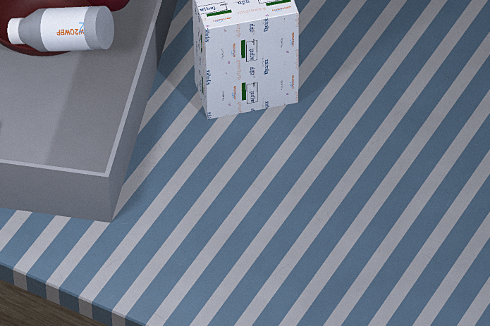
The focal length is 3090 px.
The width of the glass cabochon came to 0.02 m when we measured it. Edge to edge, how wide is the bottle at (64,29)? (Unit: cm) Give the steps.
Depth ≈ 351.7 cm
Edges: (60, 7), (61, 51)
Size in pixels = √((61 - 60)² + (51 - 7)²) = 44 px
Physical size = depth · size in pixels / focal length = 351.7 · 44 / 3090 = 5.0 cm
